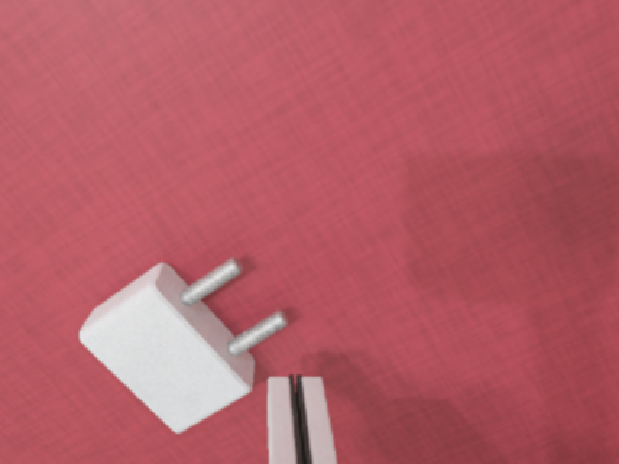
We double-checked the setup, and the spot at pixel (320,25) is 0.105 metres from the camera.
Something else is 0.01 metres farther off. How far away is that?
0.115 metres
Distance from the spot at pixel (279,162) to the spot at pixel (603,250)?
0.085 metres
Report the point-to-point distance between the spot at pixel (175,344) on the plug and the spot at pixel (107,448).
0.06 metres
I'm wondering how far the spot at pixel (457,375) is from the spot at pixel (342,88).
0.088 metres
